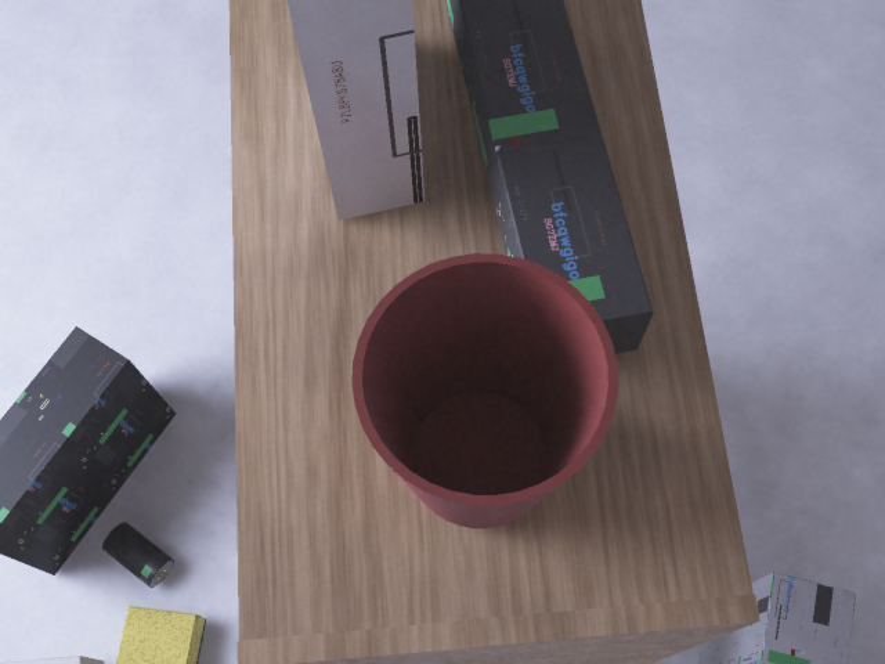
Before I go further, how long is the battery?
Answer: 6.6 cm
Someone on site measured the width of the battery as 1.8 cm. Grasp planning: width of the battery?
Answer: 1.8 cm
